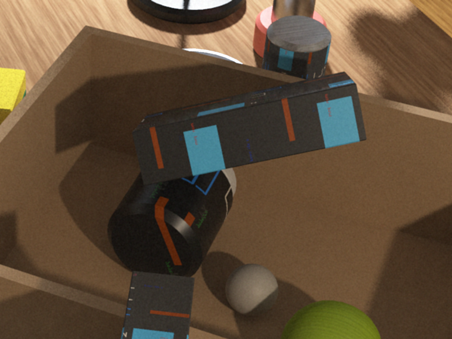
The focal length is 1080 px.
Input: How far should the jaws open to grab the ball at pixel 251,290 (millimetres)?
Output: approx. 39 millimetres
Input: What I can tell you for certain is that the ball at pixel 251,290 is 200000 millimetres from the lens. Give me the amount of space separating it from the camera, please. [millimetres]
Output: I think there's been a mix-up: it looks like 804 millimetres, not 200000 millimetres.
